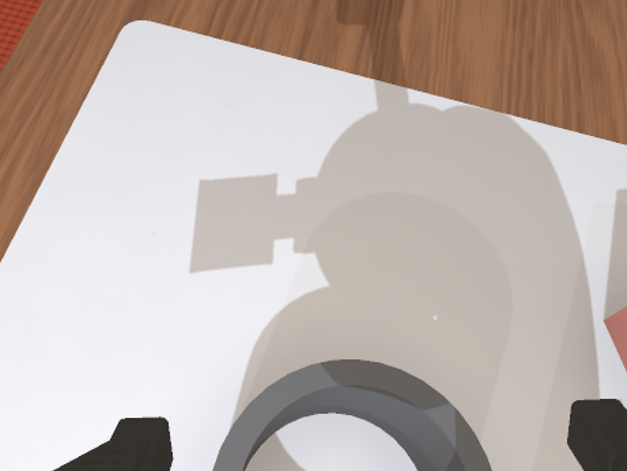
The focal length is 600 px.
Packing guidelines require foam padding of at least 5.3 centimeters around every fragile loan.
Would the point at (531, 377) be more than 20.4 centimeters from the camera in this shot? yes
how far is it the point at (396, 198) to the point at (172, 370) around 13.5 centimeters
